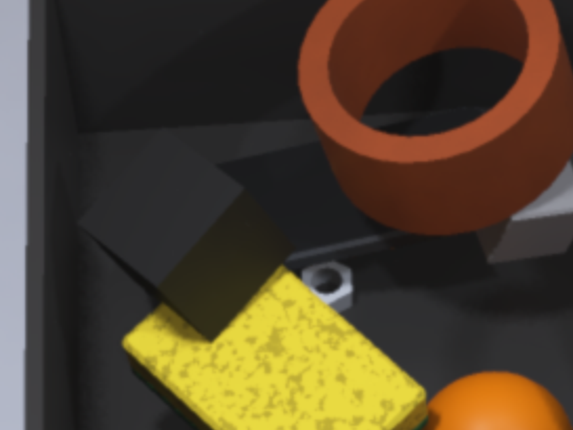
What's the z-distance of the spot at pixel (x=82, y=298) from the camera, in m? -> about 1.21 m
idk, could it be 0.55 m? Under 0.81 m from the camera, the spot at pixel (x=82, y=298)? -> no
